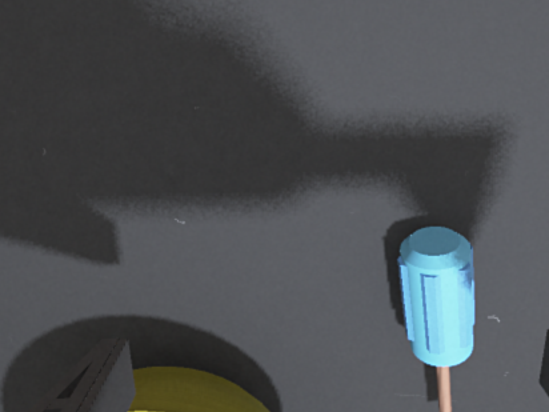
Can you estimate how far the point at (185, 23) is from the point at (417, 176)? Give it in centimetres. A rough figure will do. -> ~8 centimetres
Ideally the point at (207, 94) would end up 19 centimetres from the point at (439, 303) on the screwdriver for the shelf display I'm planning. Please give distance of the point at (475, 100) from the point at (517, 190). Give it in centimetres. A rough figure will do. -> Estimated: 4 centimetres.
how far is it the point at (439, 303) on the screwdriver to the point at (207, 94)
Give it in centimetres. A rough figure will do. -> Roughly 10 centimetres.
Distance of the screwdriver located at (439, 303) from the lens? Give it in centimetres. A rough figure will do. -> About 15 centimetres.
